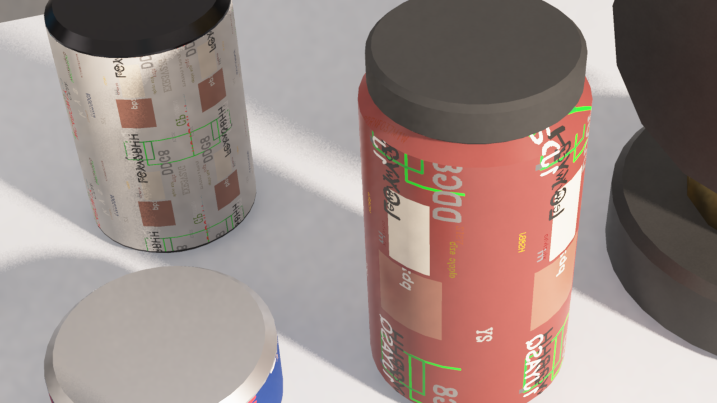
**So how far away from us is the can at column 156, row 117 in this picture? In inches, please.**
18.4 inches.

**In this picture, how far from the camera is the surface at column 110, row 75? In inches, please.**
17.8 inches.

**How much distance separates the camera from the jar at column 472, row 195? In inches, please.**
14.5 inches.

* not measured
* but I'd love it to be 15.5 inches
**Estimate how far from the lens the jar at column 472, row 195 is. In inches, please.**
14.5 inches.

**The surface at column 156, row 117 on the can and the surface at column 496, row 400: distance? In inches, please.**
6.7 inches.

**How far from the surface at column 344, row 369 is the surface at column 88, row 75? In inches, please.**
5.9 inches.

